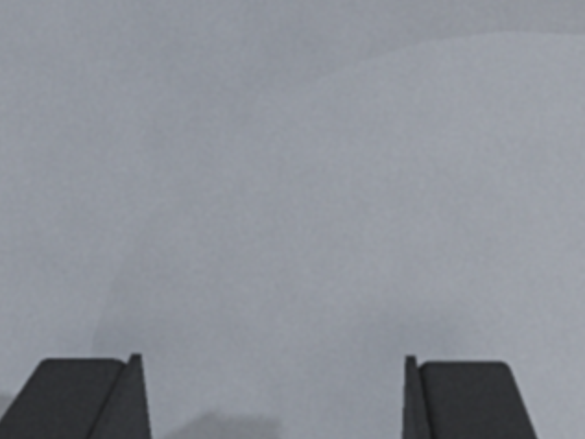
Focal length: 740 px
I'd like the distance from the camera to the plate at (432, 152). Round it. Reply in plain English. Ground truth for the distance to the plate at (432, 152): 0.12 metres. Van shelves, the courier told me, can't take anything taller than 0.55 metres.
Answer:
It's 0.12 metres.
